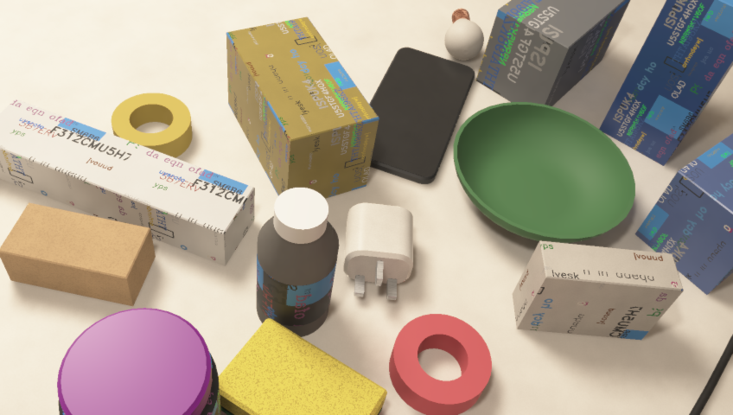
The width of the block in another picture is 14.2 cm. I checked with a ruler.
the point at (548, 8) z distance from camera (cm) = 59.3
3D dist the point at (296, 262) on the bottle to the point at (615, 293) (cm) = 20.1
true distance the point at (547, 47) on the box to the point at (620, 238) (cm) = 16.4
